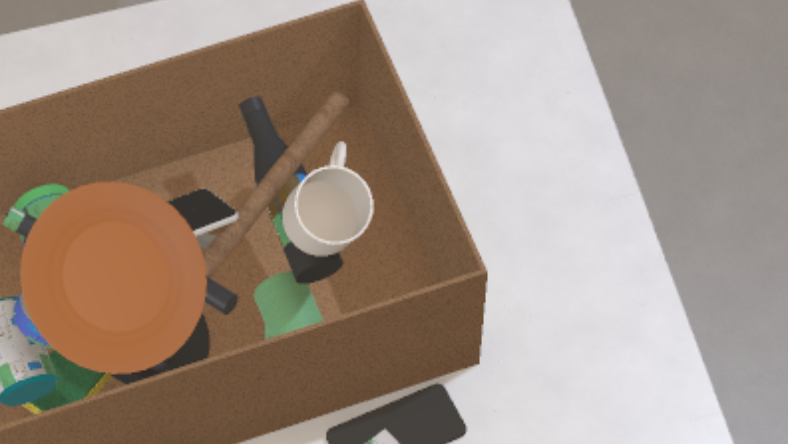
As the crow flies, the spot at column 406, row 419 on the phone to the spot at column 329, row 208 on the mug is 0.27 metres.
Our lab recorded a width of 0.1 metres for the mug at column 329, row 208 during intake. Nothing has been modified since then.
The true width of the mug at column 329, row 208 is 0.1 metres.
